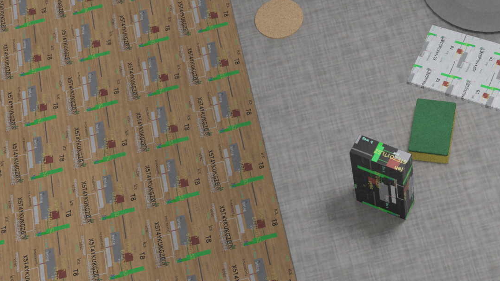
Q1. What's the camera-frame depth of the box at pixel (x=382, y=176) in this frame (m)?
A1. 1.8

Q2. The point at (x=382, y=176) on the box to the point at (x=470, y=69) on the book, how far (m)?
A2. 0.35

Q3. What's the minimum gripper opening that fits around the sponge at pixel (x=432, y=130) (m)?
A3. 0.07

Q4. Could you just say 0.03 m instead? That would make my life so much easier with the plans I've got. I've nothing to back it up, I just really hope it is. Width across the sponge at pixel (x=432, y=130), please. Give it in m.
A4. 0.07

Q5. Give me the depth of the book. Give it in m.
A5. 2.04

